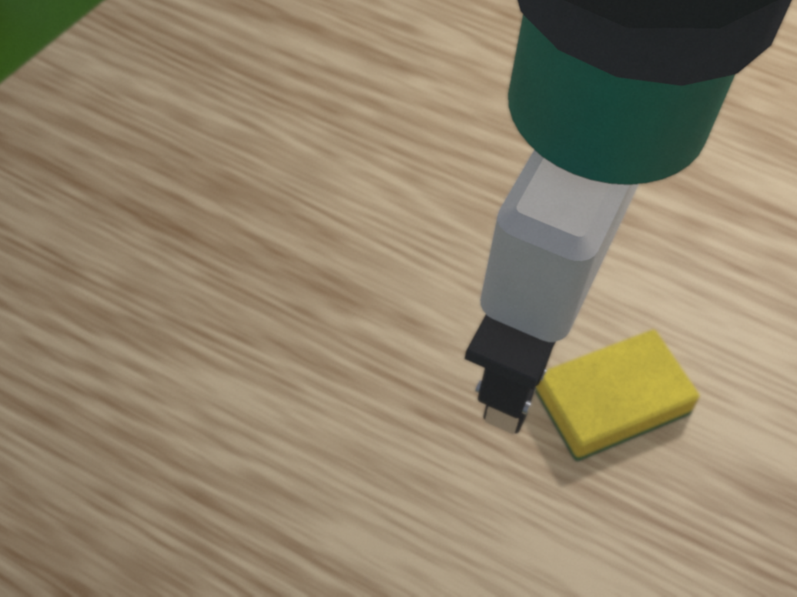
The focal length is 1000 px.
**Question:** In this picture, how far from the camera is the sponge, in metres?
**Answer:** The sponge sits 0.654 metres from the camera.

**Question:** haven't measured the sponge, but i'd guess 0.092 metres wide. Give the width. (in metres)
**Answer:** The true width of the sponge is 0.064 metres.

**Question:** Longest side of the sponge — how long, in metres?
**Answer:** The overall length of the sponge works out to 0.095 metres.

